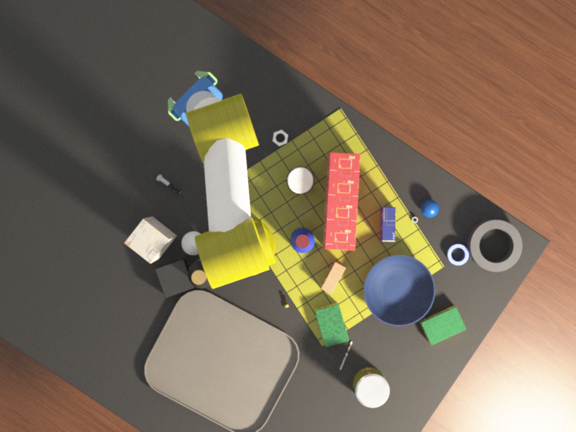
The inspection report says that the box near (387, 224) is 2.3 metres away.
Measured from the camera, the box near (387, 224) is 2.3 metres away.
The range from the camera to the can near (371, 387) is 2.28 metres.
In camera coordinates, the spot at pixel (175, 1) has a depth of 2.35 metres.
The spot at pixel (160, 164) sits 2.36 metres from the camera.
